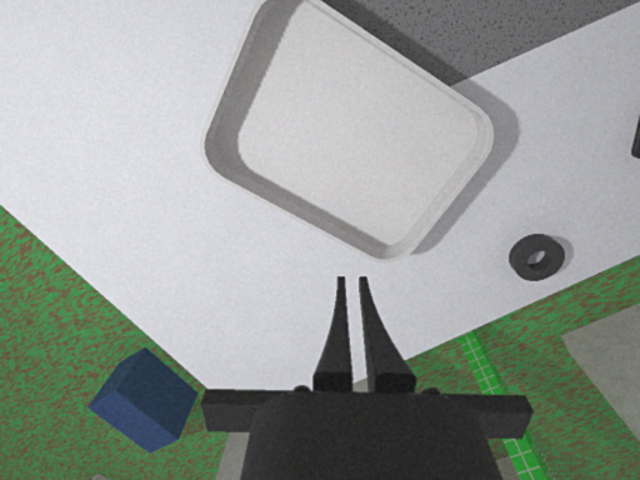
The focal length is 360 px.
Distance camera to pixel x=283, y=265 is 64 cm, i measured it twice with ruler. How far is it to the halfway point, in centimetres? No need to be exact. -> 32 cm.
